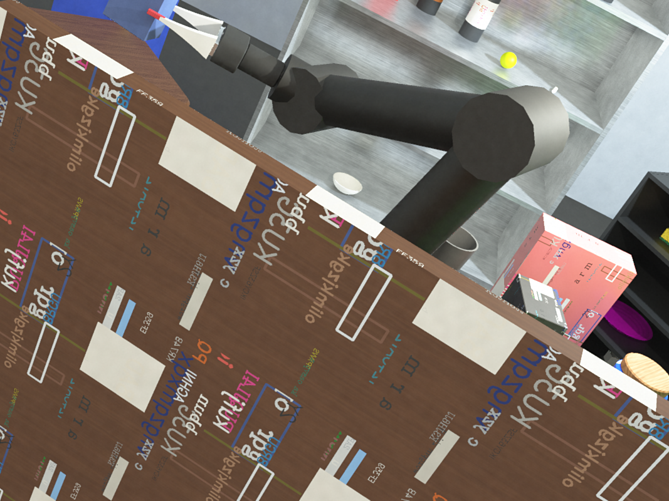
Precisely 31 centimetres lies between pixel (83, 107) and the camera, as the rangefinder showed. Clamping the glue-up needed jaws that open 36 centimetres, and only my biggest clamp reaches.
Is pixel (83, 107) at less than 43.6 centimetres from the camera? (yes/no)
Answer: Yes.
